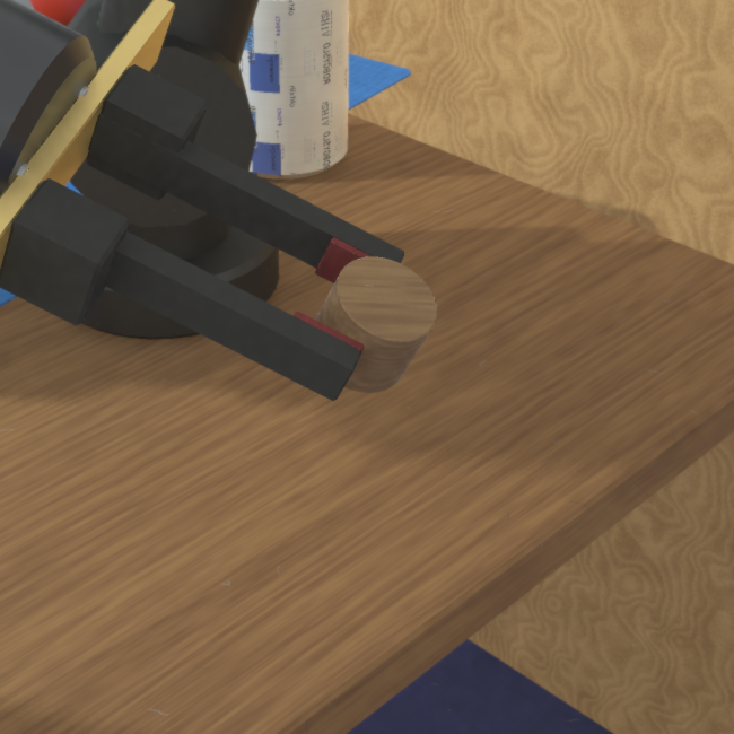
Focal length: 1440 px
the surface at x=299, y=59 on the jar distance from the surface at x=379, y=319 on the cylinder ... 592 mm.
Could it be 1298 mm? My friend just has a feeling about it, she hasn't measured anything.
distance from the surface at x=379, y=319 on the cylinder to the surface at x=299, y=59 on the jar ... 592 mm.
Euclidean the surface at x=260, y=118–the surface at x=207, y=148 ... 198 mm.
